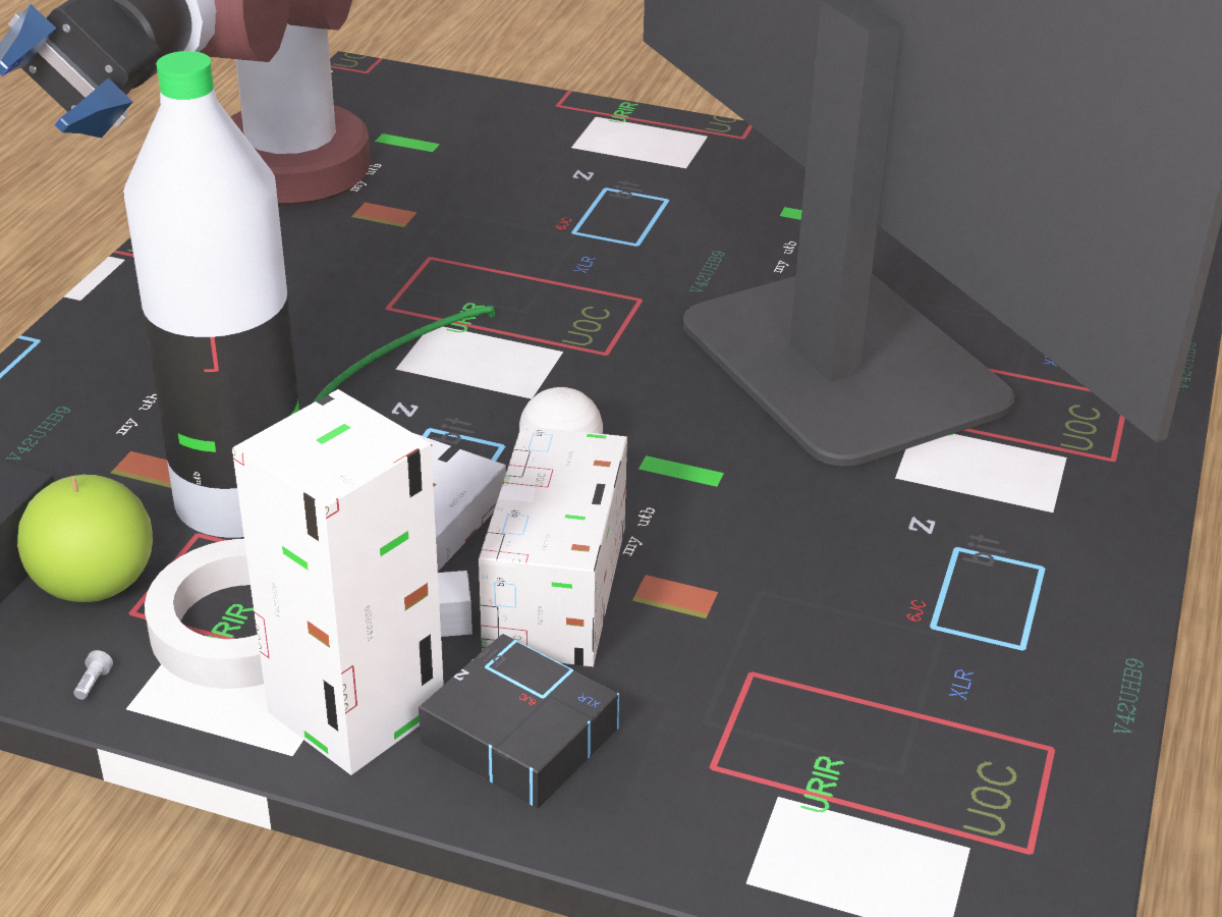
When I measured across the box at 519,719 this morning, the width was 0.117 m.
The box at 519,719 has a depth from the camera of 1.31 m.
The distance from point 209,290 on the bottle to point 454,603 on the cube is 0.304 m.
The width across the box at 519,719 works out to 0.117 m.
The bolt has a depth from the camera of 1.377 m.
